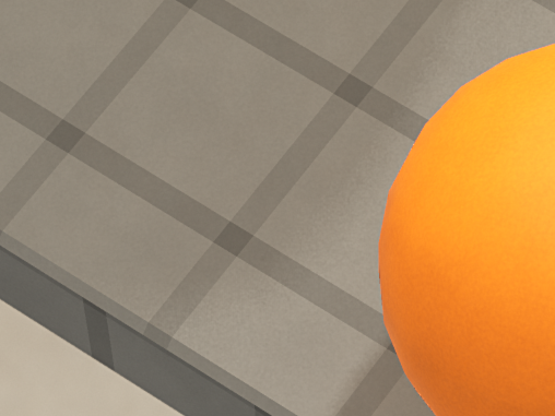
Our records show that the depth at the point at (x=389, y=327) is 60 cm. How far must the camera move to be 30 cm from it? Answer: That would be 30 cm.
